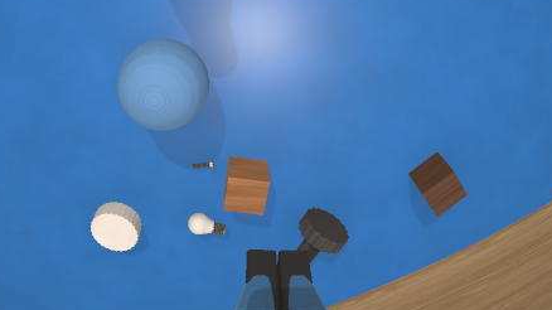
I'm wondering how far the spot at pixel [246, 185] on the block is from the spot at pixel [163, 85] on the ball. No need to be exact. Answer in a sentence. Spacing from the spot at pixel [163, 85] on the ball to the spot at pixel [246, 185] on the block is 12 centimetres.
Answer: It's 12 centimetres, as stated.
